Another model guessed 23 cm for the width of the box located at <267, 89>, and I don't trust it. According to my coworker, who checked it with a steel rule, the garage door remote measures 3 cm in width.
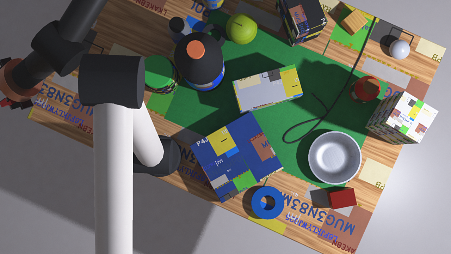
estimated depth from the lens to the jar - 131 cm
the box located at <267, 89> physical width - 7 cm
